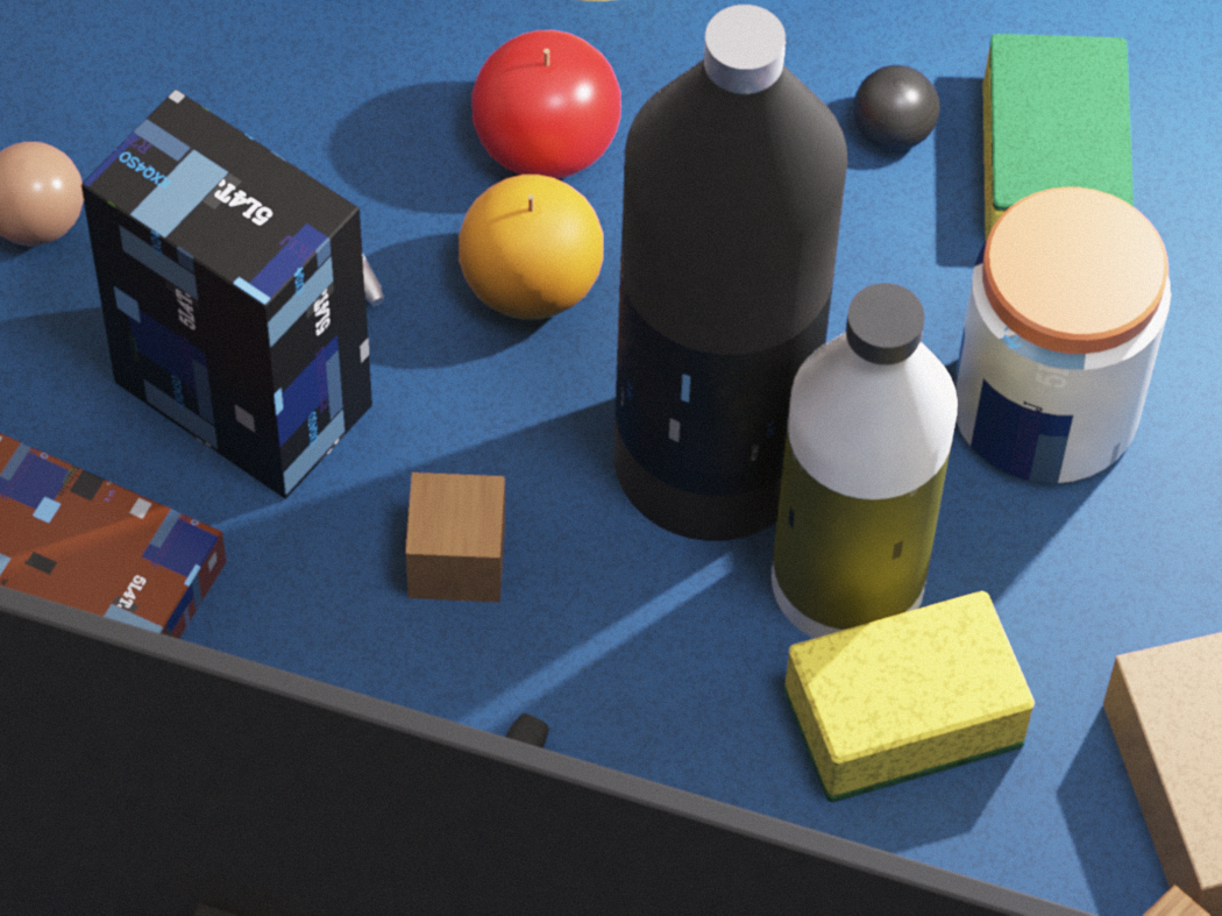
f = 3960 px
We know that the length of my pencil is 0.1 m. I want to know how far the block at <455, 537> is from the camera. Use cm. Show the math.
Physical span ≈ 4.1 cm
Edge pixels: (408, 535), (503, 539)
Span in the image = √((503 − 408)² + (539 − 535)²) = 95 px
Depth = focal length × physical span / span in the image = 3960 × 4.1 / 95 = 170.9 cm
